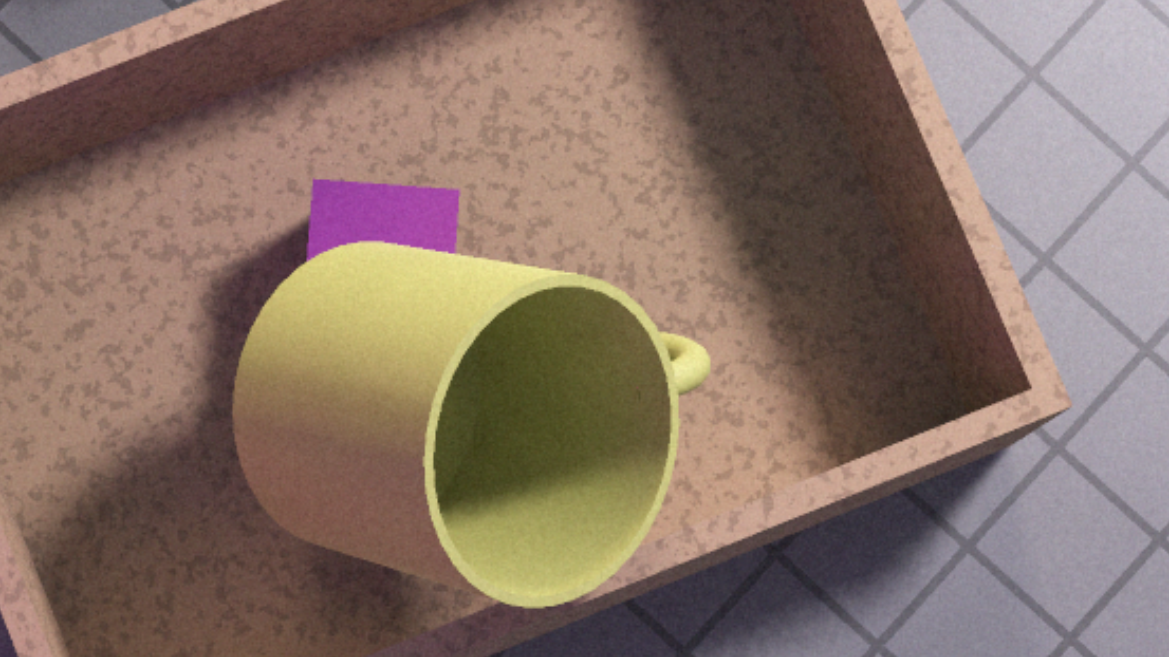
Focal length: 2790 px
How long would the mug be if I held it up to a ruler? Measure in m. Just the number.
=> 0.121
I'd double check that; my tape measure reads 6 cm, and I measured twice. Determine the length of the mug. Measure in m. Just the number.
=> 0.06
